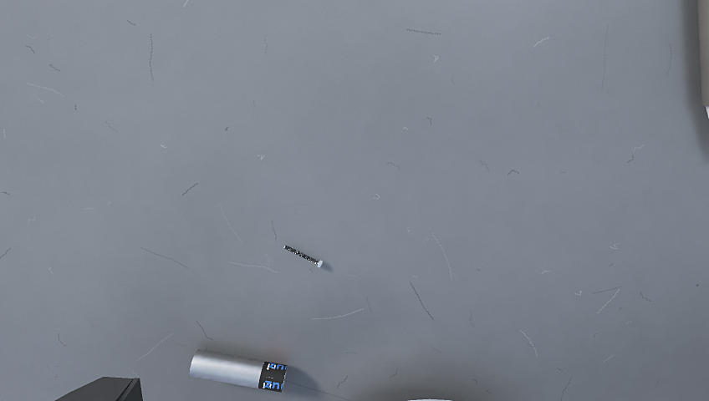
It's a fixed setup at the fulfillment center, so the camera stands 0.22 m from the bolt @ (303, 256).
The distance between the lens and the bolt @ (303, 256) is 0.22 m.
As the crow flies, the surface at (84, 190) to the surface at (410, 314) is 0.183 m.
